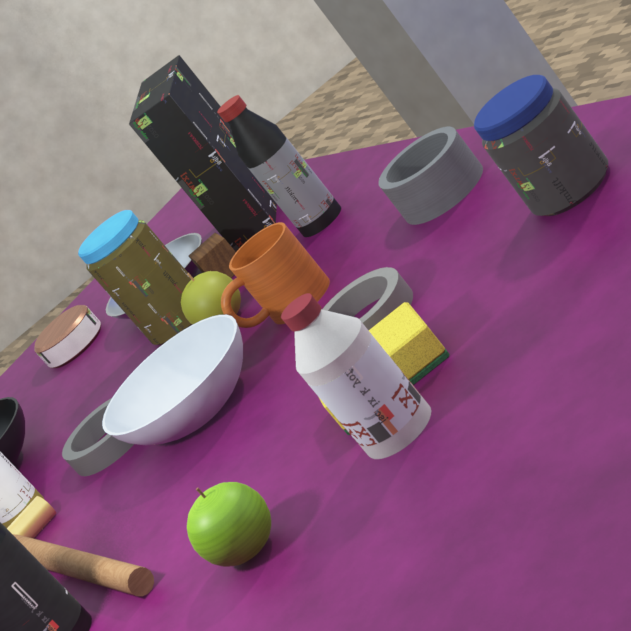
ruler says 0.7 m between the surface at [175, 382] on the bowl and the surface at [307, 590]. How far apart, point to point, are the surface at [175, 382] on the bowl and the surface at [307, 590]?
0.7 m.

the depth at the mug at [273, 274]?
2.34 m.

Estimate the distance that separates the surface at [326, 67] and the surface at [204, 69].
0.48 m.

